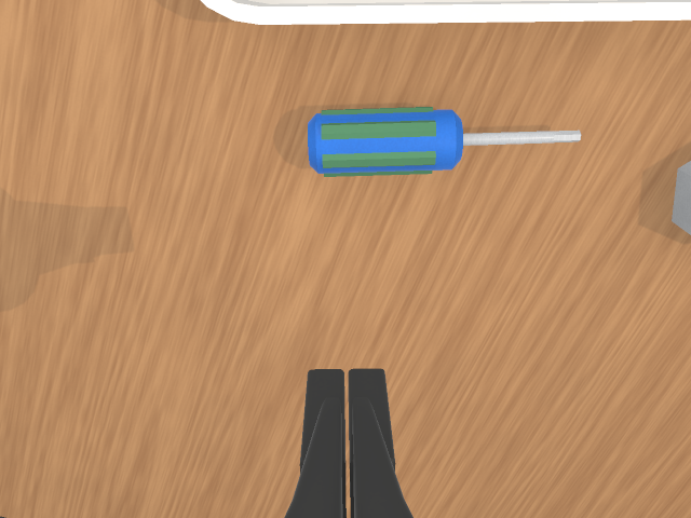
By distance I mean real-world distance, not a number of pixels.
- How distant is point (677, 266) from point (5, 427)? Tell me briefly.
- The 3D distance between point (5, 427) and point (677, 266) comes to 31.6 cm.
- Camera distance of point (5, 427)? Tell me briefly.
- The distance between the lens and point (5, 427) is 28.8 cm.
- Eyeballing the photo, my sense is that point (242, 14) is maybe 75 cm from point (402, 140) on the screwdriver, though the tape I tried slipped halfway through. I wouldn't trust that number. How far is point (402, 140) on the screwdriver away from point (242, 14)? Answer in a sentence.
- The 3D distance between point (402, 140) on the screwdriver and point (242, 14) comes to 6.6 cm.
